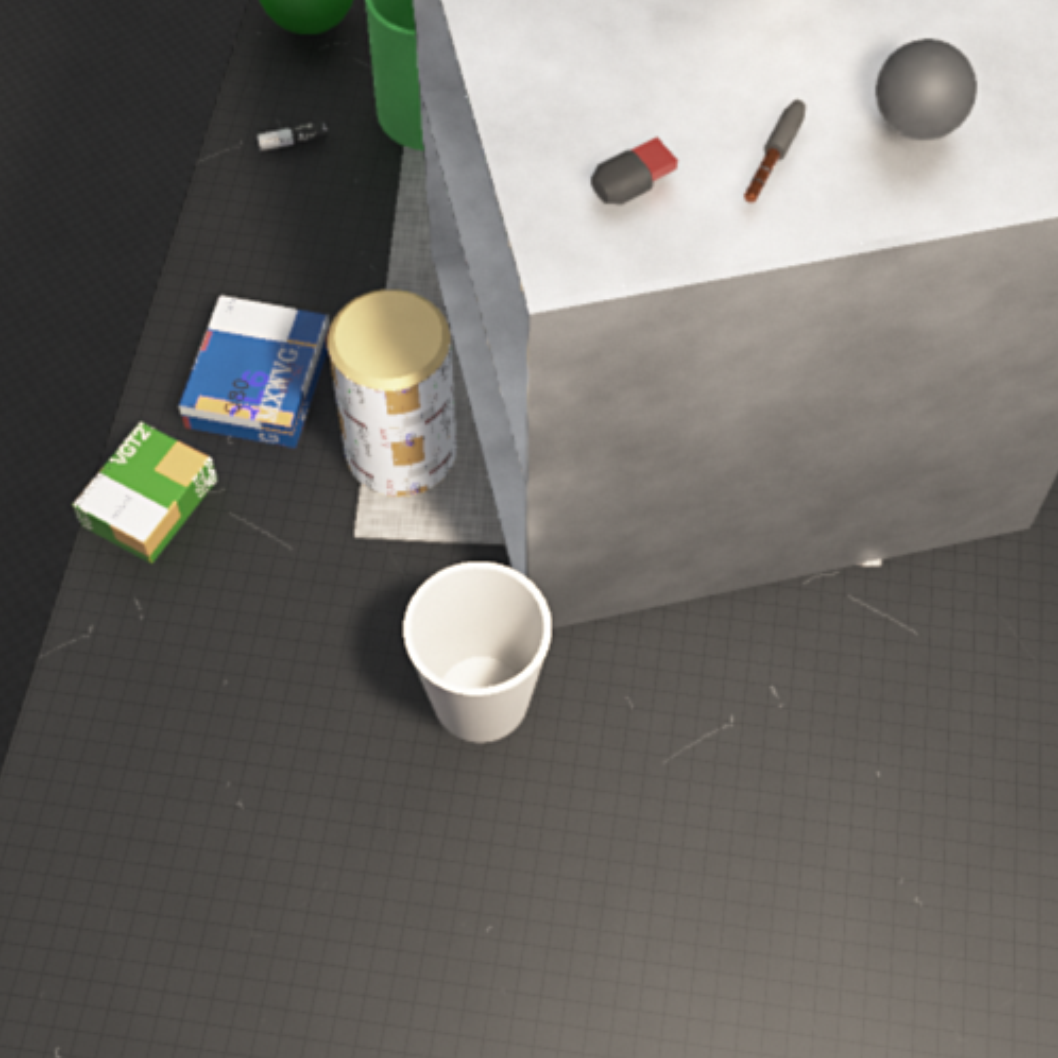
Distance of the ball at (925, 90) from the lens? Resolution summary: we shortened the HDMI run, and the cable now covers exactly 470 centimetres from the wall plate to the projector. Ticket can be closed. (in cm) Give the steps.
Physical span ≈ 4.3 cm
Edges: (876, 89), (976, 89)
Apparent span = 976 - 876 = 100 px
Focal length ≈ 1810 px
Distance = focal length × physical span / apparent span = 1810 × 4.3 / 100 = 77.8 cm
